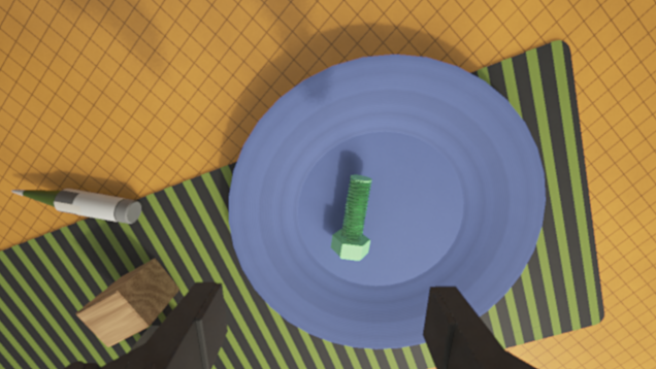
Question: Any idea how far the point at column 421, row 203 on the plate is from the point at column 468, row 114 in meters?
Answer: 0.071 meters

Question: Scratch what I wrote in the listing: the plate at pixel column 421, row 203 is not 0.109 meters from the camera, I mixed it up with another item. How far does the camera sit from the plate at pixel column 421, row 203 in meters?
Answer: 0.212 meters

